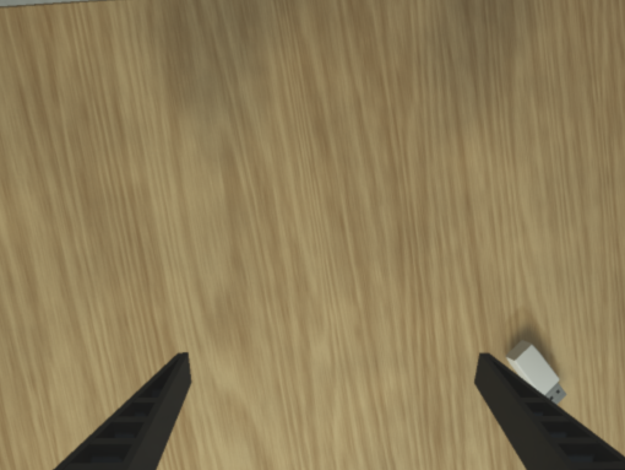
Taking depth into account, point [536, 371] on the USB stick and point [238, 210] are 0.183 m apart.
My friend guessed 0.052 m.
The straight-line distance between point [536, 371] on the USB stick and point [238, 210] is 0.183 m.
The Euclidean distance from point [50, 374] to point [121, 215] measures 0.081 m.
